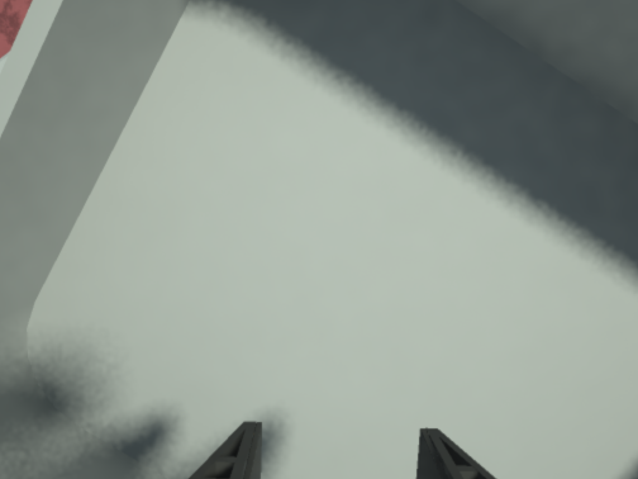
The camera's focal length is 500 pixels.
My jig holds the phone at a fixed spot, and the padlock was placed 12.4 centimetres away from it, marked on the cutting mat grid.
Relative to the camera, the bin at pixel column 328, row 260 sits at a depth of 22.4 centimetres.
